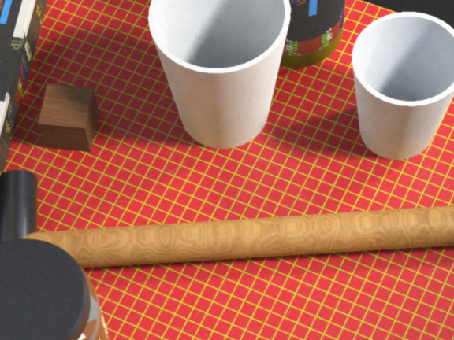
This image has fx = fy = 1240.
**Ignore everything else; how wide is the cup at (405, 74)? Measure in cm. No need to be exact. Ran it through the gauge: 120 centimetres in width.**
That 120 centimetres doesn't fit this picture. I'd estimate 6 centimetres.

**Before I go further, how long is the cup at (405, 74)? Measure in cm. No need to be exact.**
9 centimetres

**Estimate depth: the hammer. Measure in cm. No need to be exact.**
79 centimetres

